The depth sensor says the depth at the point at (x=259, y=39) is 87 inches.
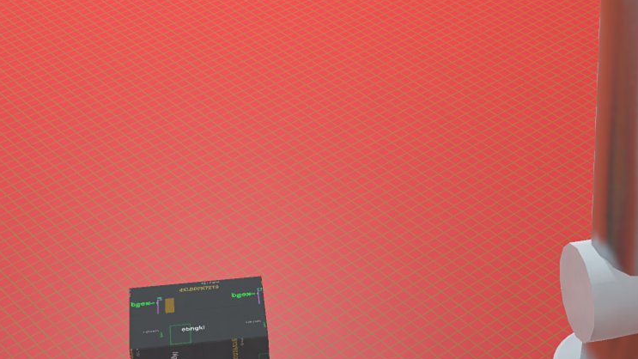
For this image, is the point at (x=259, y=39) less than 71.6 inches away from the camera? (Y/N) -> N.
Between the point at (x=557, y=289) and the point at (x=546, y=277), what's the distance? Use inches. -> ~1 inch.
